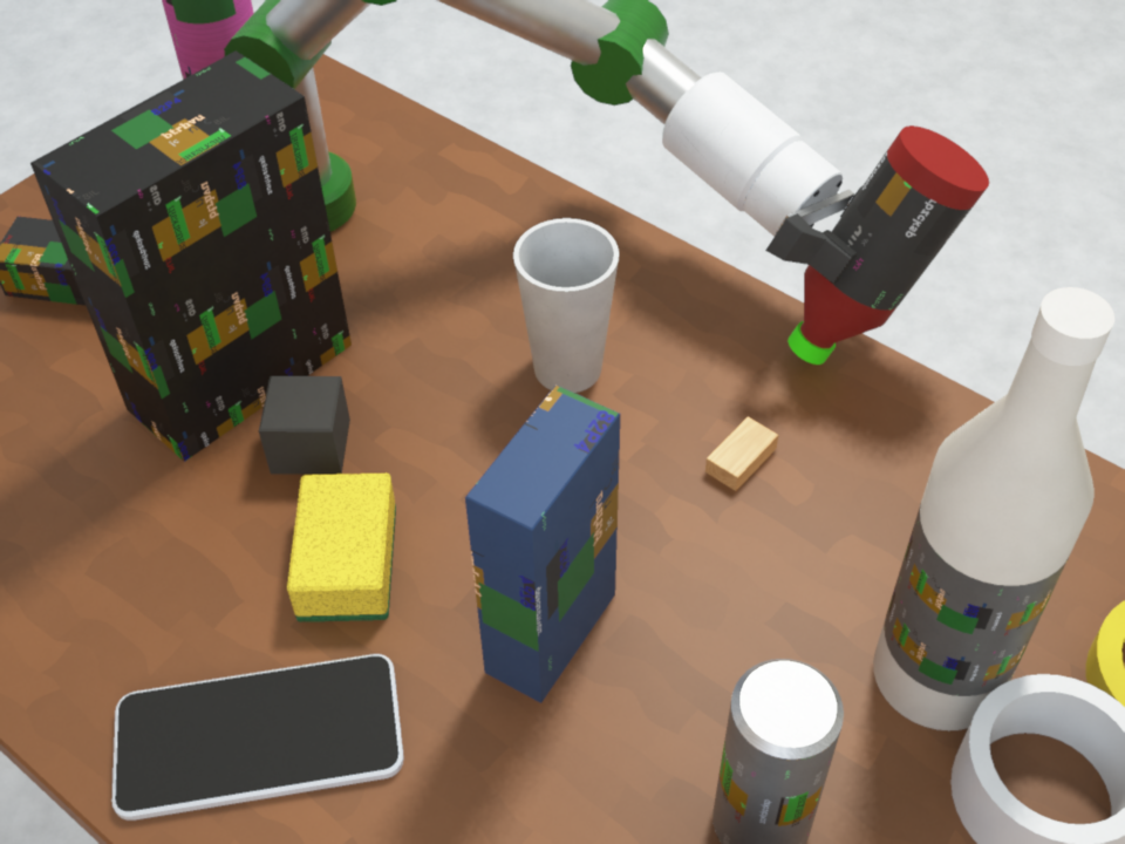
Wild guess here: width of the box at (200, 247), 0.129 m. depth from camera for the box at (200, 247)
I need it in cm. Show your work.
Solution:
Physical size ≈ 16.0 cm
Edge pixels: (85, 305), (325, 210)
Size in pixels = √((325 − 85)² + (305 − 210)²) = 258 px
Focal length ≈ 1390 px
Depth = focal length × physical size ÷ size in pixels = 1390 × 16.0 ÷ 258 = 86.2 cm
